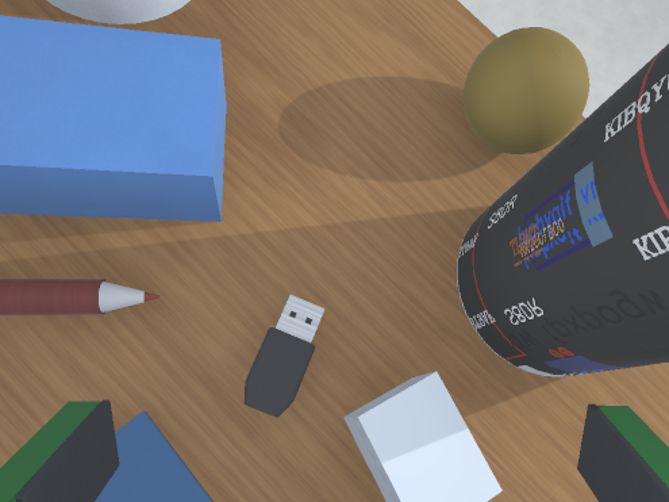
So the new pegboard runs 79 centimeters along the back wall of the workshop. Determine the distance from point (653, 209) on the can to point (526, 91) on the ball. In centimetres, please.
About 8.3 centimetres

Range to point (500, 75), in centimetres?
About 15.8 centimetres

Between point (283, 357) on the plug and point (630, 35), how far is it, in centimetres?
About 175.3 centimetres

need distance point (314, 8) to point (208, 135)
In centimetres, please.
About 9.4 centimetres

